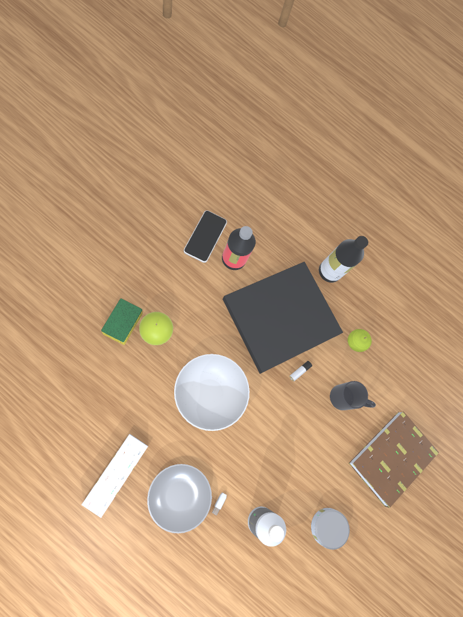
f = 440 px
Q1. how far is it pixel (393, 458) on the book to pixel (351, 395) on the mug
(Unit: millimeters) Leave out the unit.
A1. 183

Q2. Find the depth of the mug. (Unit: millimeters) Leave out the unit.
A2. 1150

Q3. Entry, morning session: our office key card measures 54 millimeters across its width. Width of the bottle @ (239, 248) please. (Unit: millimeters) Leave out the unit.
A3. 62

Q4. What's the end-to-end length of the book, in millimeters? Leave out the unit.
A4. 200

